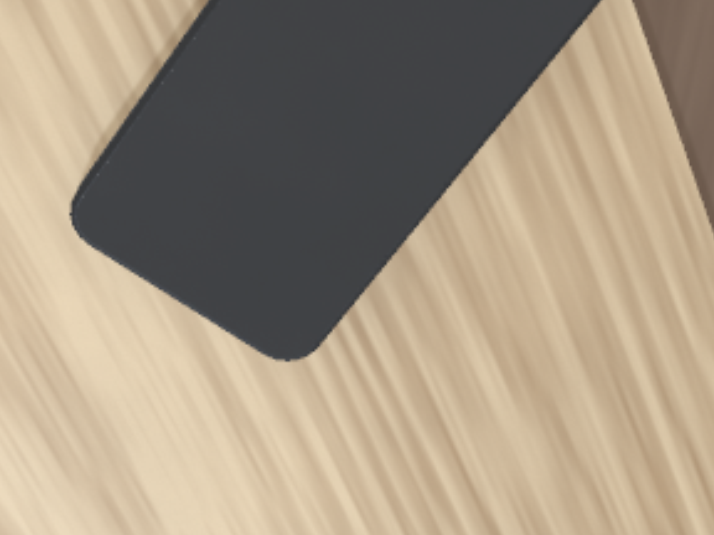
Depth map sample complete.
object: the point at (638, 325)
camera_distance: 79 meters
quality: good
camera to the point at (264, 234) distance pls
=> approx. 0.364 meters
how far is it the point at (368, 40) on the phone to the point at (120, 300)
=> approx. 0.098 meters
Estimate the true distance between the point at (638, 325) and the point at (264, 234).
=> approx. 0.102 meters
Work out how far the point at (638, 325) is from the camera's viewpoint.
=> About 0.385 meters, going by the photo. Is 79 meters a typo?
